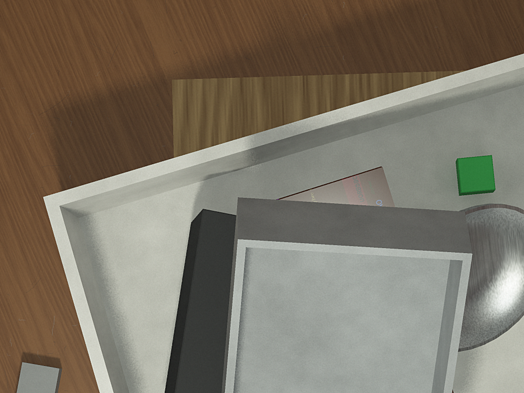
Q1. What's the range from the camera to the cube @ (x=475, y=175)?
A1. 1.68 meters

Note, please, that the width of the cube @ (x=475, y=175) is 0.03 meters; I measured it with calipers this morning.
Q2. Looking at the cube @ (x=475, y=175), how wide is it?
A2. 0.03 meters

